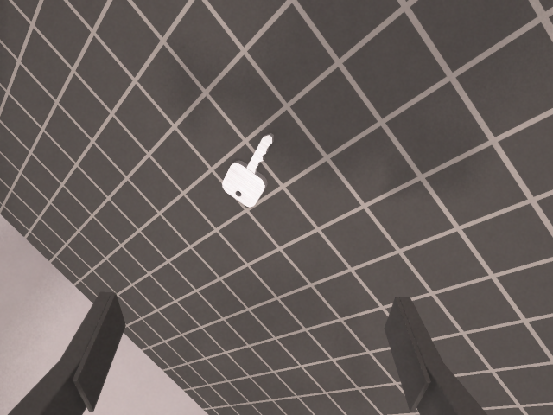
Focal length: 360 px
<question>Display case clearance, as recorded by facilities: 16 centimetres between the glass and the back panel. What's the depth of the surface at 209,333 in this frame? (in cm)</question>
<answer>Relative to the camera, the surface at 209,333 sits at a depth of 31.2 cm.</answer>
